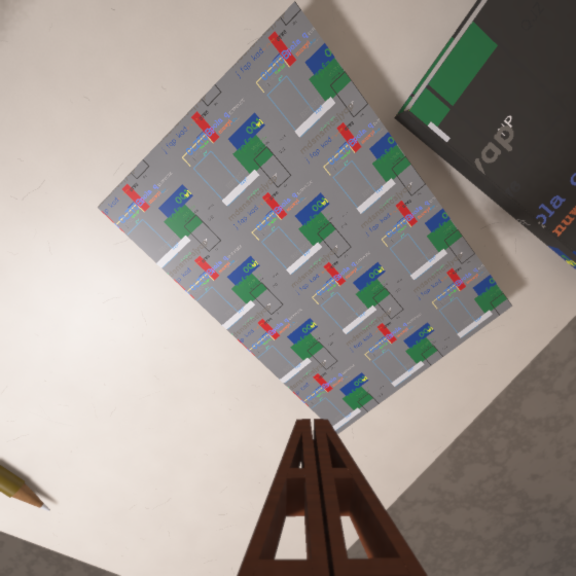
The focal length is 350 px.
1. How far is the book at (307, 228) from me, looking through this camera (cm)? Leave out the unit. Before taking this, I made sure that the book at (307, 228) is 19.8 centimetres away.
19.8
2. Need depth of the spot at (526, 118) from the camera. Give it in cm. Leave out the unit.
18.5
